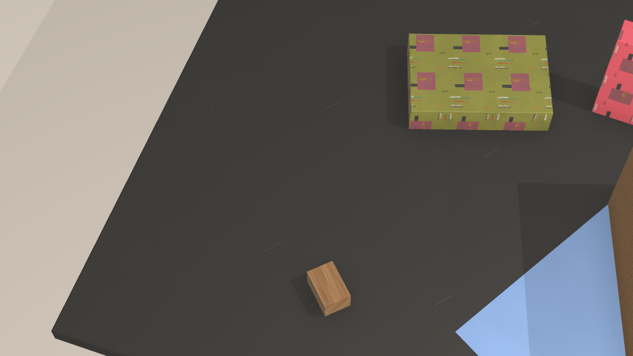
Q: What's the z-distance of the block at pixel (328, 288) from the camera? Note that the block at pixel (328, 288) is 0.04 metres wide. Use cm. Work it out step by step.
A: Actual size = 4.0 cm (from the question)
Endpoints: (314, 295), (342, 281)
Apparent size = √((342 − 314)² + (295 − 281)²) = 31 px
Focal length ≈ 1140 px
Depth = focal length × actual size ÷ apparent size = 1140 × 4.0 ÷ 31 = 147.1 cm
